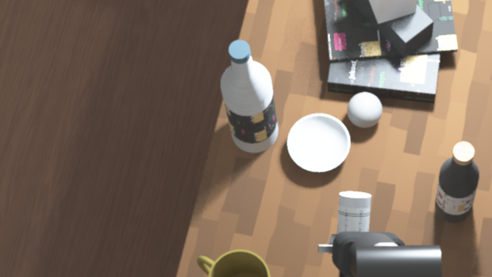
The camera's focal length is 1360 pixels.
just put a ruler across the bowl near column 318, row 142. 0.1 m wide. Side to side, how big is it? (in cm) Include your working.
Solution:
True size = 10.0 cm, as given
Answer: 10.0 cm
